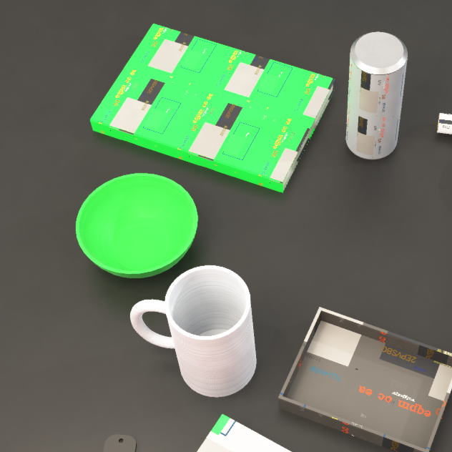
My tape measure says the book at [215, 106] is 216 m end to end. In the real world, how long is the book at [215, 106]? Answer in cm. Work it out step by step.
216 m can't be right, so I'll go by the picture.
Distance from the camera ~ 103.8 cm
Edges: (120, 74), (310, 136)
Apparent span = sqrt((310 - 120)**2 + (136 - 74)**2) = 200 px
Focal length ~ 1000 px
Real span = distance from the camera * apparent span / focal length = 103.8 * 200 / 1000 = 20.8 cm
